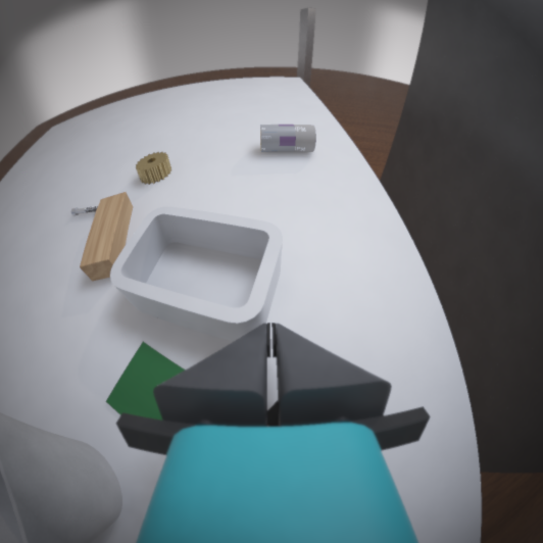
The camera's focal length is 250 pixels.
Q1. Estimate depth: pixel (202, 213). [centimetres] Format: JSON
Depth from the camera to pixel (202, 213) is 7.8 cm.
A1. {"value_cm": 7.8}

